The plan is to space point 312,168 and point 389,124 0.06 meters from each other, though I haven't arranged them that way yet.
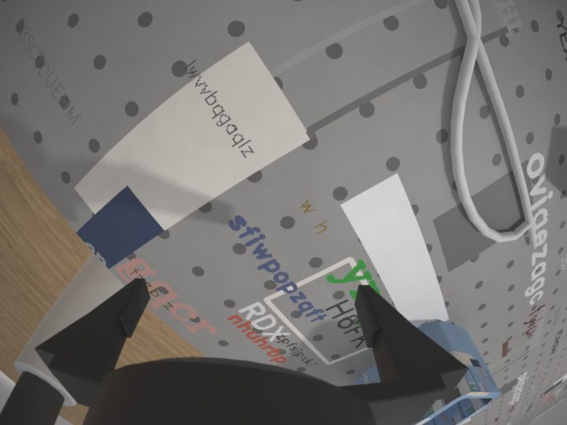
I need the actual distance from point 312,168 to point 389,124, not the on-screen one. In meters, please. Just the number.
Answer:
0.04
